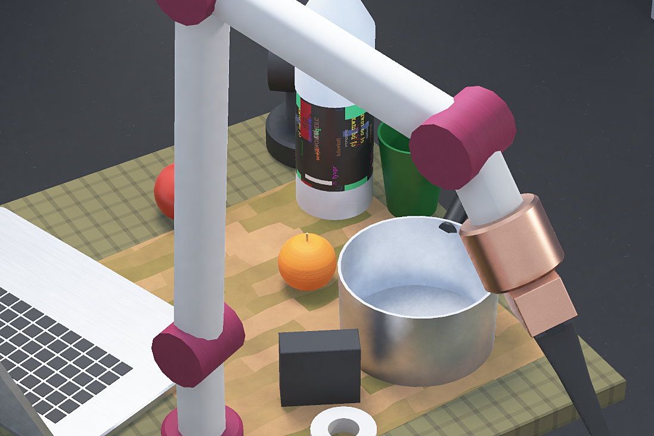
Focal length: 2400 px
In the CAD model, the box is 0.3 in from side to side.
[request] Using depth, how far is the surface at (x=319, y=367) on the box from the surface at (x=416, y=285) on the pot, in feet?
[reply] 0.7 feet.
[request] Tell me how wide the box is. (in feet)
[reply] 0.3 in can't be right. It looks like about 0.3 feet.
